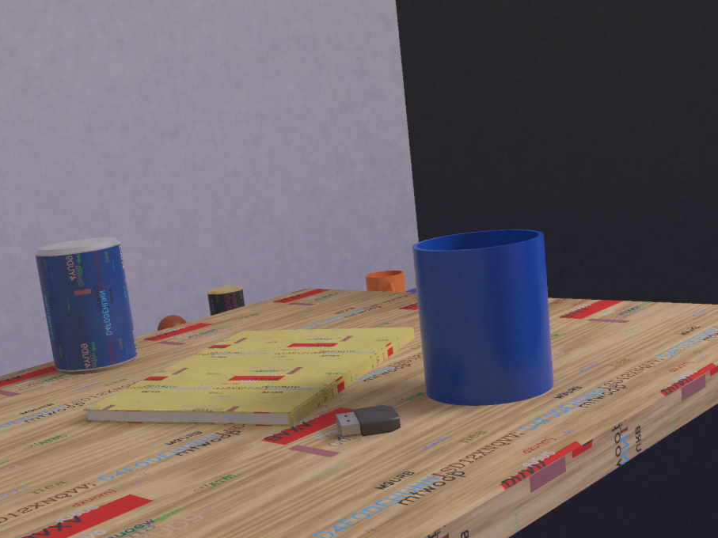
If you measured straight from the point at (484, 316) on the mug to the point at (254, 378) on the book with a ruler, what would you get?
around 7.7in

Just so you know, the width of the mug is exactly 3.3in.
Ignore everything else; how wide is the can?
around 2.8in

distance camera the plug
around 25.5in

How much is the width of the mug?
3.3in

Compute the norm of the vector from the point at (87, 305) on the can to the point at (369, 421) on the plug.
around 13.7in

